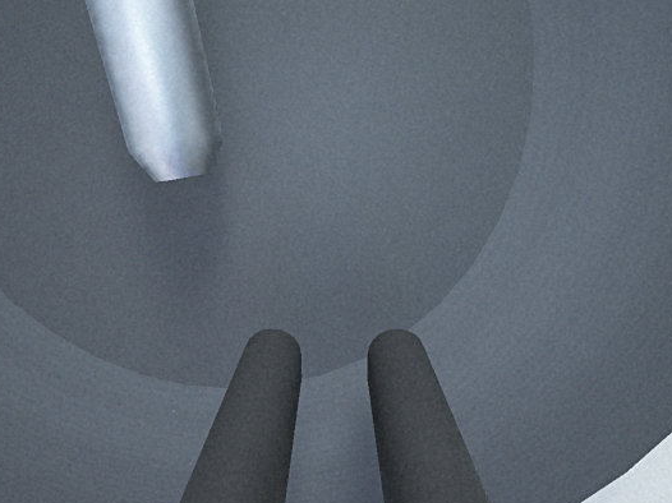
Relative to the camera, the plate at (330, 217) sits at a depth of 10.2 centimetres.
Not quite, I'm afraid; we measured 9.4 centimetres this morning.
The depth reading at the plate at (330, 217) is 9.4 centimetres.
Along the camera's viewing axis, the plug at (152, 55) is 6.7 centimetres out.
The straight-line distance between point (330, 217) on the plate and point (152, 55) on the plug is 4.8 centimetres.
